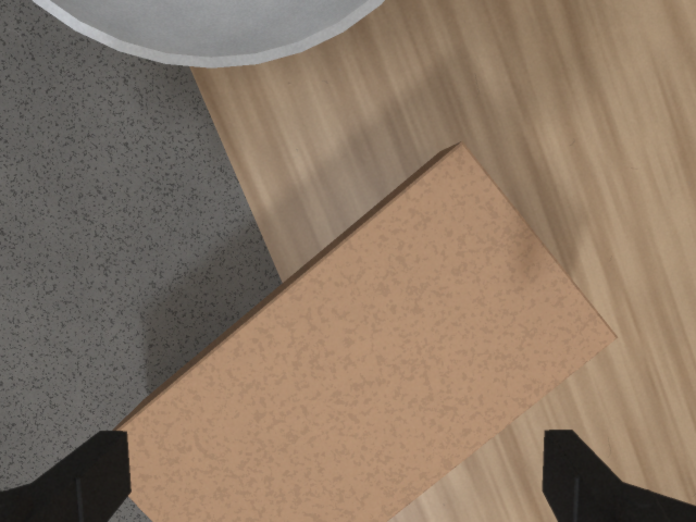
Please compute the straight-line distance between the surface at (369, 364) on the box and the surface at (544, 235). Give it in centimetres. 9
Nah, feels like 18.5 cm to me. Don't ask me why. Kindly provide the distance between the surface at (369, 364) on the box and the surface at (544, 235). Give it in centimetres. 9
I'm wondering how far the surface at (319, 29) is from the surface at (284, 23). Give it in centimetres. 2
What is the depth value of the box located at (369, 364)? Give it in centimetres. 17.6
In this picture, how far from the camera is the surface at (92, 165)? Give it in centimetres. 22.1
